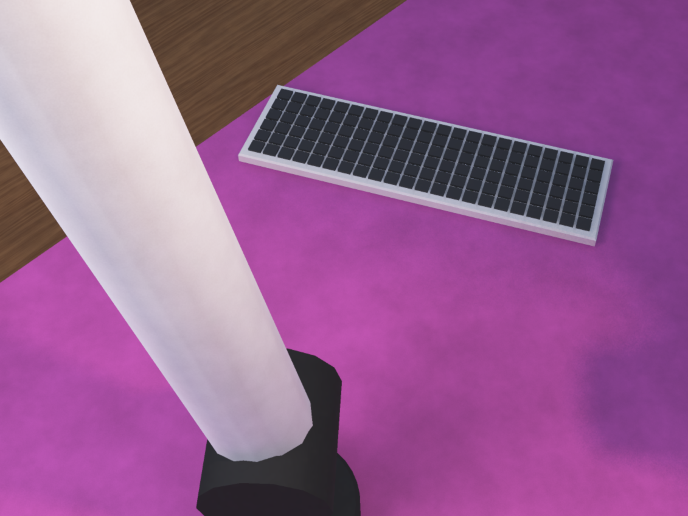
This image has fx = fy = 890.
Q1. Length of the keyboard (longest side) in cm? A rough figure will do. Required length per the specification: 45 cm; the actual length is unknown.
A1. 43 cm.

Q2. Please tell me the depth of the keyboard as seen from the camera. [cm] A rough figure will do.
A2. 107 cm.

